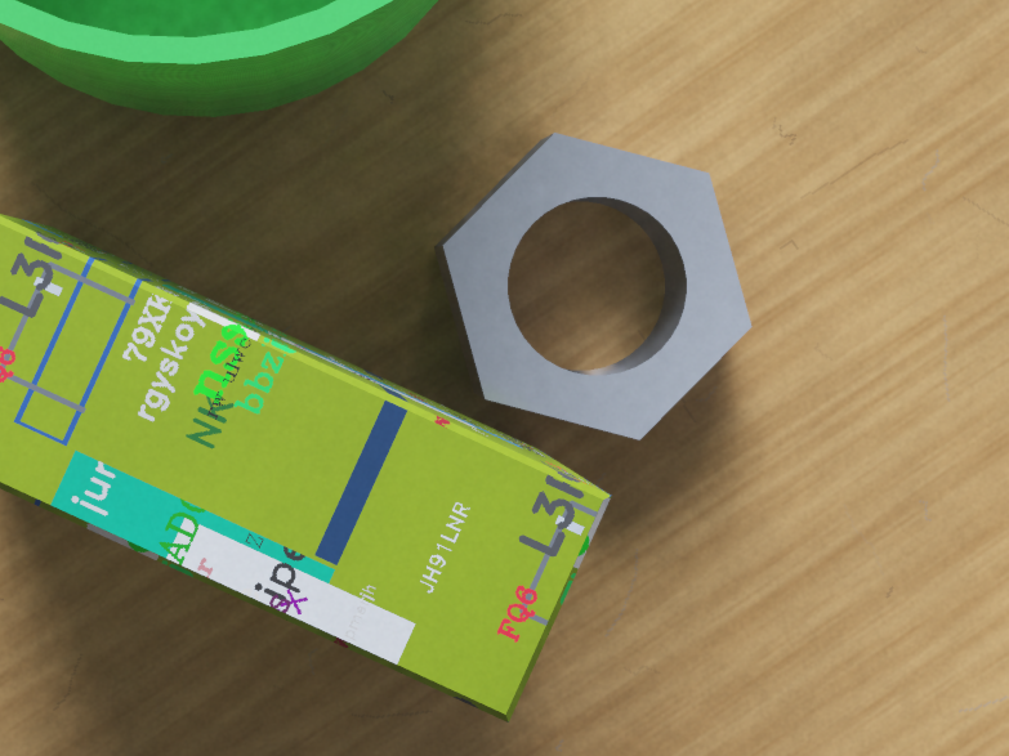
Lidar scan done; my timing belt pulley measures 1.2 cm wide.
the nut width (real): 4.5 cm
